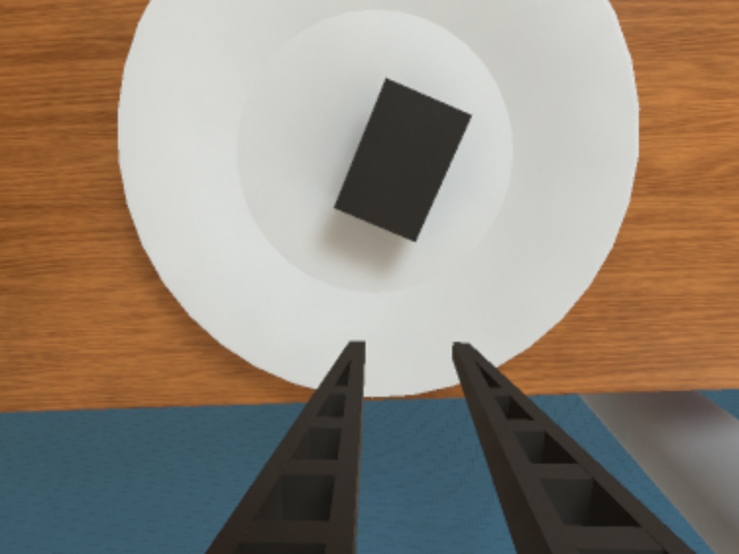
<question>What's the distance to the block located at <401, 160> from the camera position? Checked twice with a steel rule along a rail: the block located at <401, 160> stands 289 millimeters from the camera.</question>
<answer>The distance from the camera to the block located at <401, 160> is 289 millimeters.</answer>
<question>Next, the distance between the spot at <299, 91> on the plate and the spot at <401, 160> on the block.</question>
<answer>The direct distance between the spot at <299, 91> on the plate and the spot at <401, 160> on the block works out to 101 millimeters.</answer>
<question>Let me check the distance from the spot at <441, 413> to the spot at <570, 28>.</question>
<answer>The vector from the spot at <441, 413> to the spot at <570, 28> has a length of 1386 millimeters.</answer>
